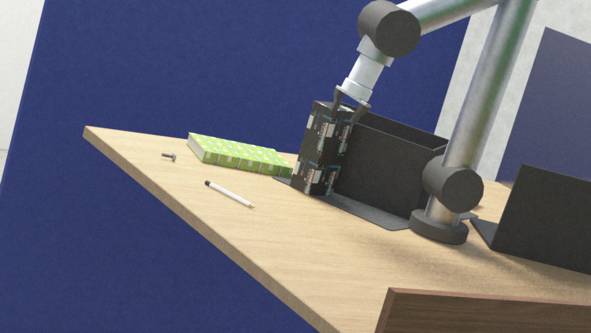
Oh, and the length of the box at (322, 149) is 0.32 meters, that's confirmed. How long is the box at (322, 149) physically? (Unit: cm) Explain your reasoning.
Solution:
True size = 32.0 cm (your figure)
There's nothing to calculate: the length is 32.0 cm.
